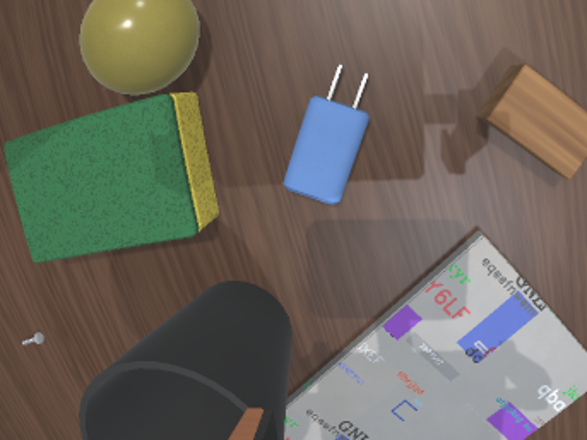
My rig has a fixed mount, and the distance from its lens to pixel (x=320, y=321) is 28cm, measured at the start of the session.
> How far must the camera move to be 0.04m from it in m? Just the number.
0.24
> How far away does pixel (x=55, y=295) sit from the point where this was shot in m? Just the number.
0.308
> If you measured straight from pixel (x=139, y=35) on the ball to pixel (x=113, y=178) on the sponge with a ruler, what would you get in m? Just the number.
0.071
